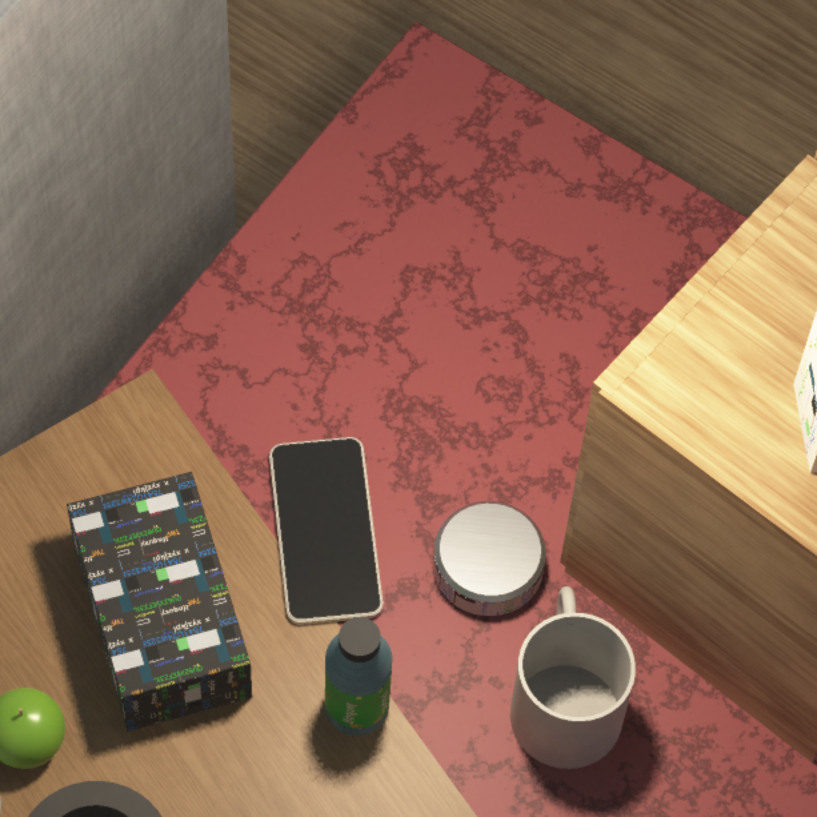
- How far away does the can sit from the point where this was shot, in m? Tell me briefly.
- Approximately 2.24 m.
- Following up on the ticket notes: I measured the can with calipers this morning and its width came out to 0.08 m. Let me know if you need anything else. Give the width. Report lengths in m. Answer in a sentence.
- No need to estimate: it's 0.08 m.
